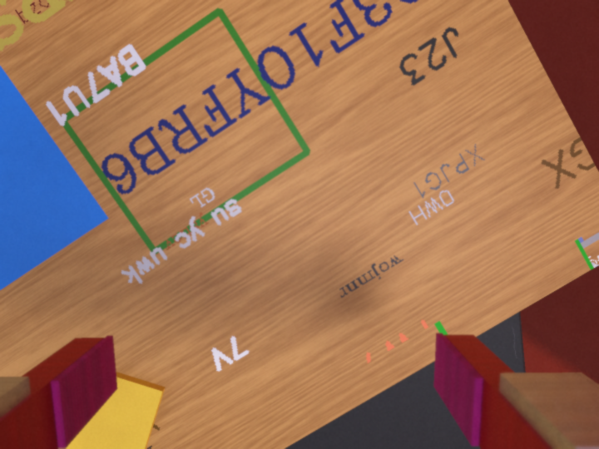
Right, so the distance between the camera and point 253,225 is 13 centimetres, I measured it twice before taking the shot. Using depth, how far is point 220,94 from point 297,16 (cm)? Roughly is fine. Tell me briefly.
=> Straight line: 4 centimetres.
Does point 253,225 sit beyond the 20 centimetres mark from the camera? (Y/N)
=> N
